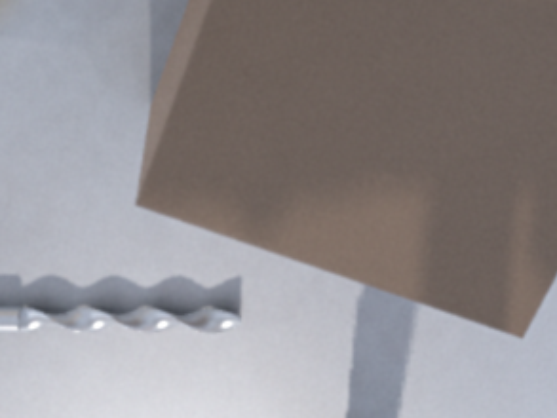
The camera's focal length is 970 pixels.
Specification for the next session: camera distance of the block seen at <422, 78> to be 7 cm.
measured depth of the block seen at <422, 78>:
9 cm
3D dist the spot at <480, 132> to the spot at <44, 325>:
8 cm
